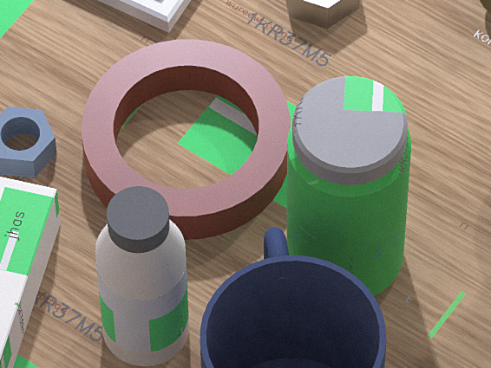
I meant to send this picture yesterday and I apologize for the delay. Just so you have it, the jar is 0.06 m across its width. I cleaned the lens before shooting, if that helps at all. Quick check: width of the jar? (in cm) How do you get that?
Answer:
Real size ≈ 6.0 cm, as given
There's nothing to calculate: the width is 6.0 cm.
